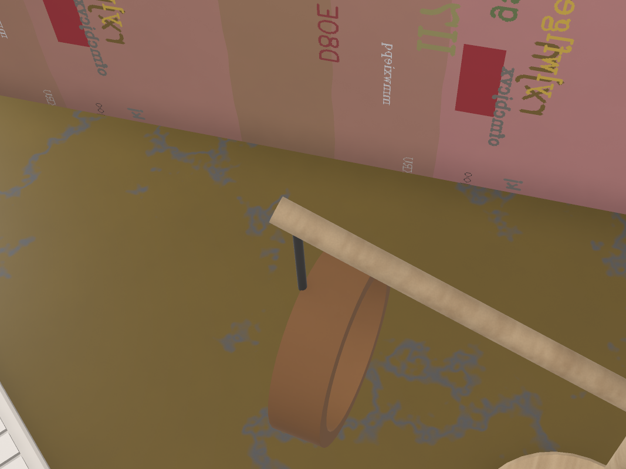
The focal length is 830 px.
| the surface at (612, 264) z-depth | 58.4 cm. |
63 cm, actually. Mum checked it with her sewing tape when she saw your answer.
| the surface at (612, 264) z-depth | 63 cm. |
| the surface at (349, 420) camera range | 56.5 cm. |
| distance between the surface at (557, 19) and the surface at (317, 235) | 29.1 cm. |
